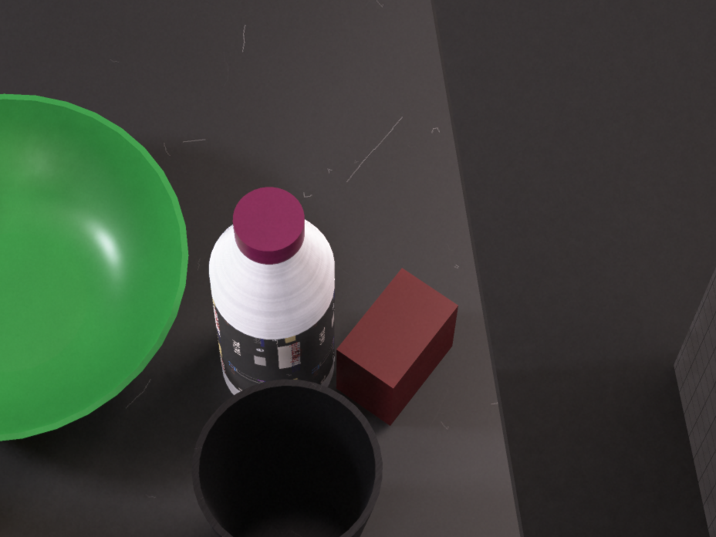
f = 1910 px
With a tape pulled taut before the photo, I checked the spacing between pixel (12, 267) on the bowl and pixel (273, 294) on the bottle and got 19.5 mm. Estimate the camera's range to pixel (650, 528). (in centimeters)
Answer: 179.7 centimeters
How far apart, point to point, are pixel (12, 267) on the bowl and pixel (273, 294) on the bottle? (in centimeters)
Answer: About 19.5 centimeters, going by the photo. Is 19.5 mm a typo?
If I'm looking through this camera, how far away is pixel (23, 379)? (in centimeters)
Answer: 93.1 centimeters
